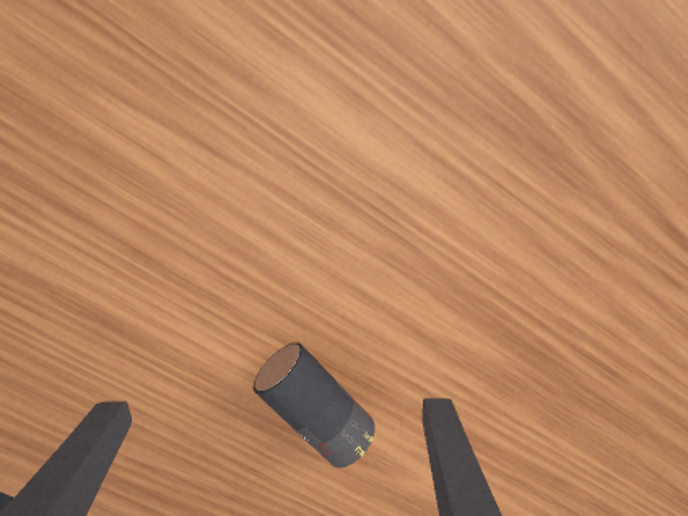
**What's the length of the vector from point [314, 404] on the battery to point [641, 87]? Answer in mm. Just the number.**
162

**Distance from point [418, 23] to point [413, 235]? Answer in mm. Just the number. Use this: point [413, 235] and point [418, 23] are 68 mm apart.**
68

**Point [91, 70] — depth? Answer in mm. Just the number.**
140

